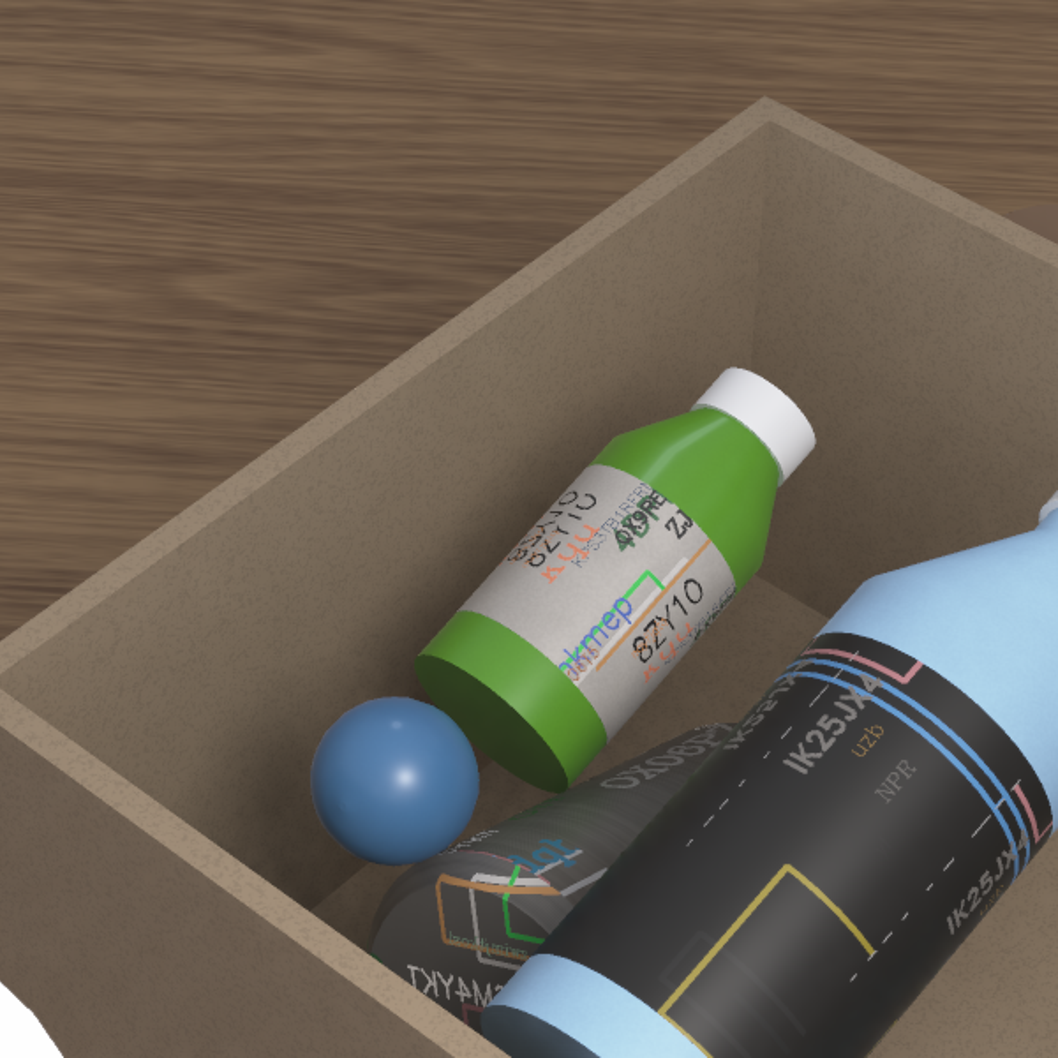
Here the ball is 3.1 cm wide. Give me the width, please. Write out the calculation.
Actual span = 3.1 cm, as given
So the width is 3.1 cm.
